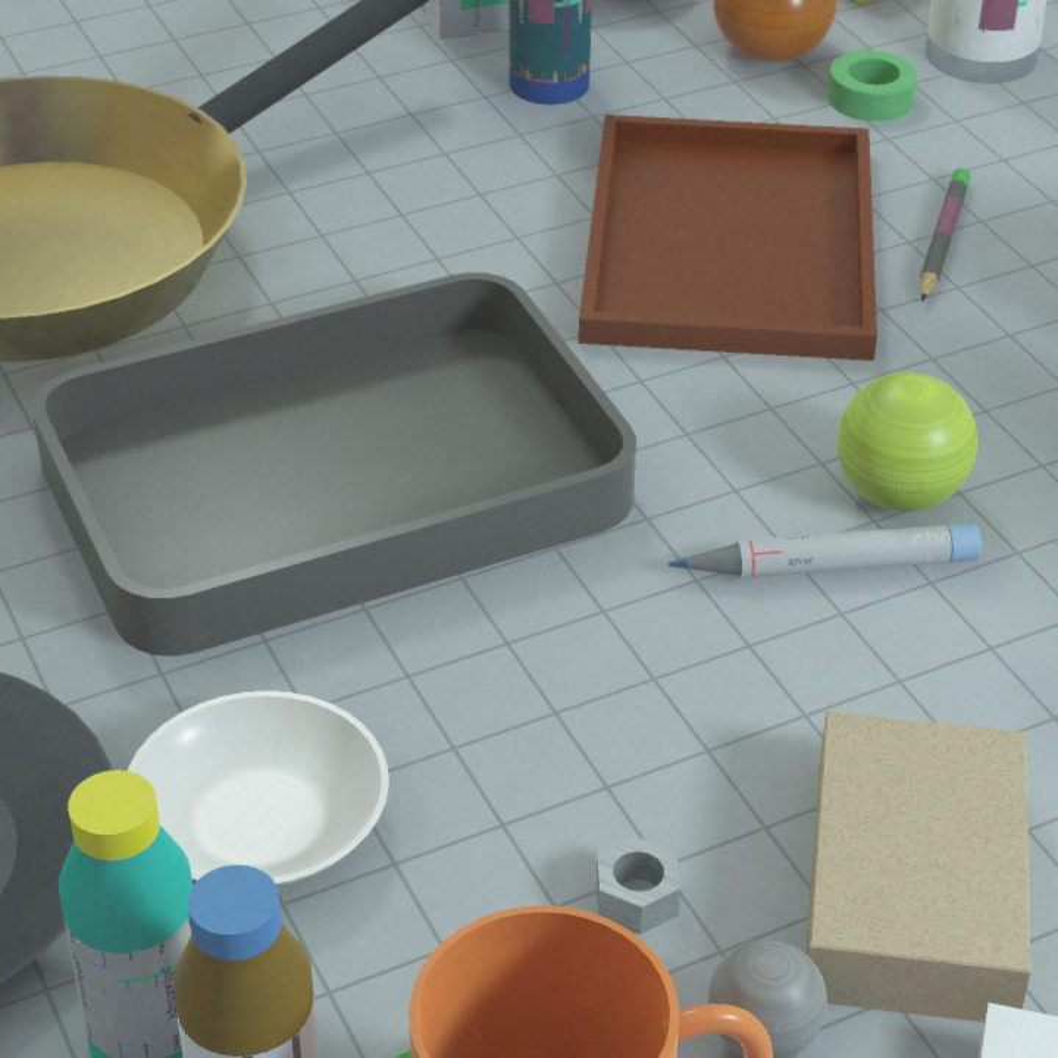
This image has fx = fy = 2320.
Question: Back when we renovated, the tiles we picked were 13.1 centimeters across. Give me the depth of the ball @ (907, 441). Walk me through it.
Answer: Real size ≈ 6.5 cm
Edges: (857, 490), (955, 392)
Apparent size = √((955 − 857)² + (490 − 392)²) = 139 px
Depth = focal length × real size / apparent size = 2320 × 6.5 / 139 = 108.5 cm
